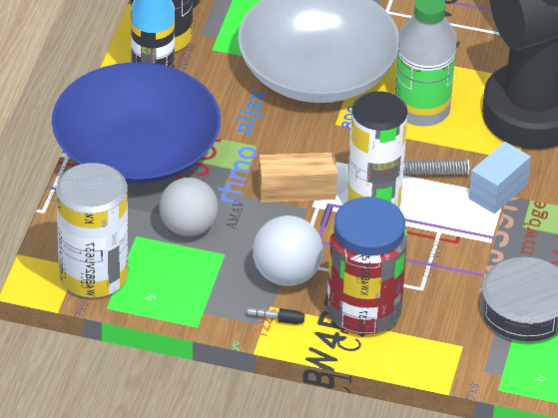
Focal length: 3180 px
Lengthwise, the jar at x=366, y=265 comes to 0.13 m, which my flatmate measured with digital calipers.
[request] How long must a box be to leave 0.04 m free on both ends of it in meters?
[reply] 0.21 m
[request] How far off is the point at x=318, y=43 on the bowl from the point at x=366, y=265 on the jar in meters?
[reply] 0.41 m
